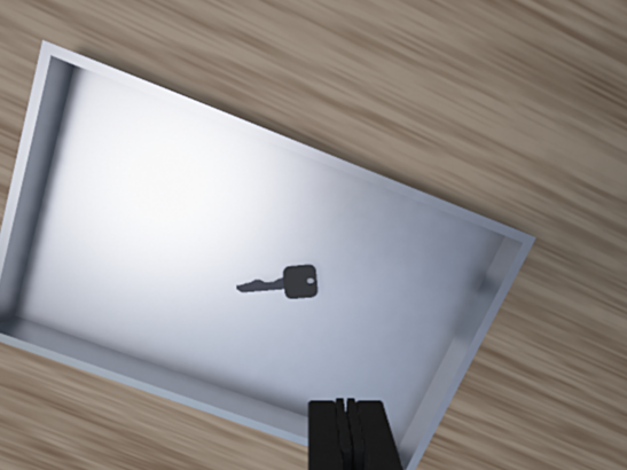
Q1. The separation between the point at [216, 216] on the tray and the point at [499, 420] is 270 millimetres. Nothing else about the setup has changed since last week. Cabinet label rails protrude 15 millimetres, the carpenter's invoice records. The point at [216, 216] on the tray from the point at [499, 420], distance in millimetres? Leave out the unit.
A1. 270

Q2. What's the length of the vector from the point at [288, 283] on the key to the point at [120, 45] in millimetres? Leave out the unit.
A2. 192

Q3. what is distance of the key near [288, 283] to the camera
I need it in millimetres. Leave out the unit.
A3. 292

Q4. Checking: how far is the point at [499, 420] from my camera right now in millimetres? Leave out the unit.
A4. 320

